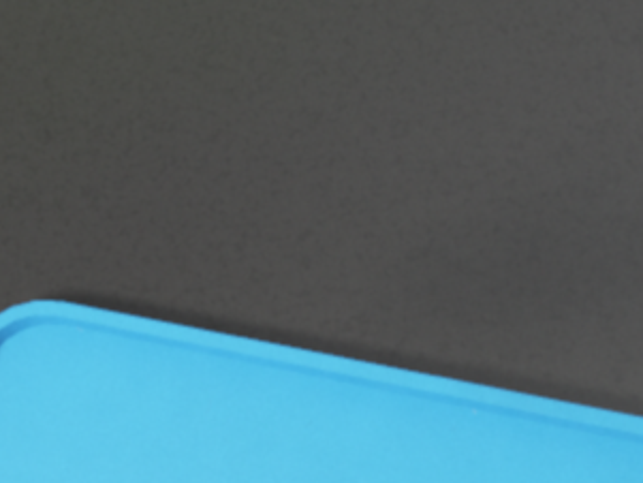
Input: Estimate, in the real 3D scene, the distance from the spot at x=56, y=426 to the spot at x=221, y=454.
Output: 0.058 m.
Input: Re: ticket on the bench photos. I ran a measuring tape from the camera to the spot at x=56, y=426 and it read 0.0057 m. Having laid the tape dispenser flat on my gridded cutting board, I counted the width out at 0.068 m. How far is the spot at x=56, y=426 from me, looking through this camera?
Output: It looks closer to 0.272 m, so I'd double-check that 0.0057 m.
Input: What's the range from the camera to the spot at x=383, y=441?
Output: 0.265 m.
